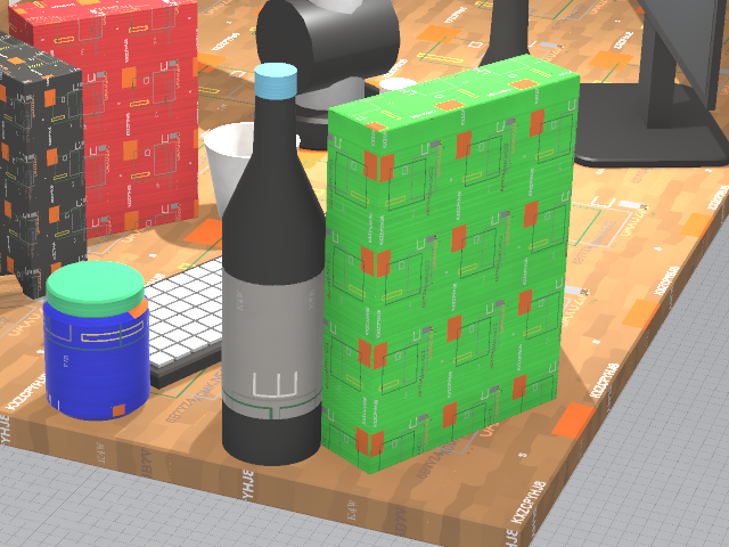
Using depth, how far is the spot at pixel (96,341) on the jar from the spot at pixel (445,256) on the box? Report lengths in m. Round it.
Going straight from the spot at pixel (96,341) on the jar to the spot at pixel (445,256) on the box covers 0.3m.
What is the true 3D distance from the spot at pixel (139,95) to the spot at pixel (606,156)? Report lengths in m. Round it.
From the spot at pixel (139,95) to the spot at pixel (606,156) it is 0.5m.
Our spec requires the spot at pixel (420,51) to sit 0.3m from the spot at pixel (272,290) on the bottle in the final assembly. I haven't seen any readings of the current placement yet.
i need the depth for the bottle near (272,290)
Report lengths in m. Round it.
The camera is separated from the bottle near (272,290) by 1.6m.
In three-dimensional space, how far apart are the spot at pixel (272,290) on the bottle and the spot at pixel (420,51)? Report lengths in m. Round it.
The vector from the spot at pixel (272,290) on the bottle to the spot at pixel (420,51) has a length of 1m.
